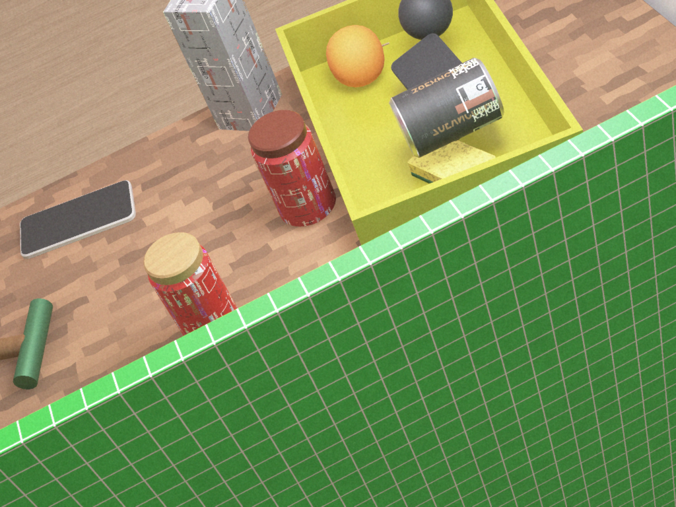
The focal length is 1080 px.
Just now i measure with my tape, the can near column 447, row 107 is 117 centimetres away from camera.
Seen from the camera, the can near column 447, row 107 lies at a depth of 117 centimetres.
